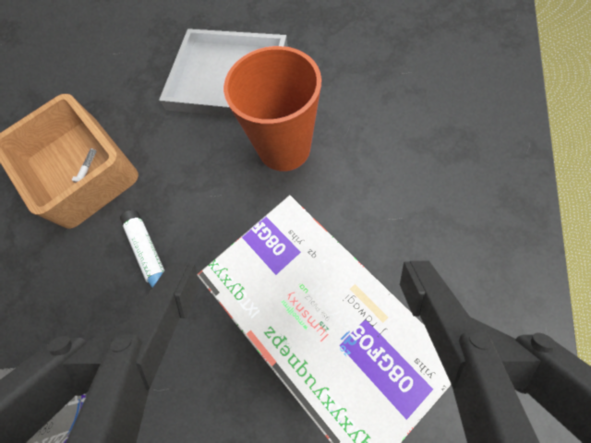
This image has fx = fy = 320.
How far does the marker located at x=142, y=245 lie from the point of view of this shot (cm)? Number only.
26

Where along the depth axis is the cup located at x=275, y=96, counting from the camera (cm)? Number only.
27

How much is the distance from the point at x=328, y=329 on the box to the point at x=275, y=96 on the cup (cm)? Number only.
20

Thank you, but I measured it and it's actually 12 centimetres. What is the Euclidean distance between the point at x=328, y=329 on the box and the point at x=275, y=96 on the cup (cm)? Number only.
12

